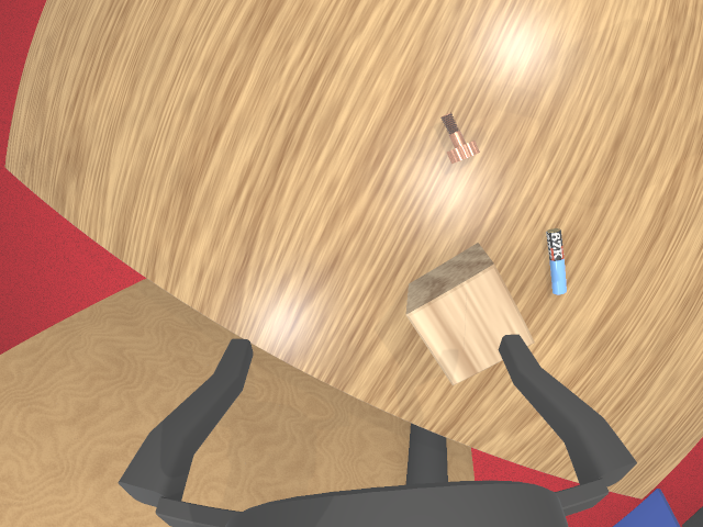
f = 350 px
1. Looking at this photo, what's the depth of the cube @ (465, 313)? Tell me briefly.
I'd say 17.9 cm.
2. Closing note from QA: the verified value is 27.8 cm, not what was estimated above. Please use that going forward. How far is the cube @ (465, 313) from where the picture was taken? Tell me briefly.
Depth: 27.8 cm.
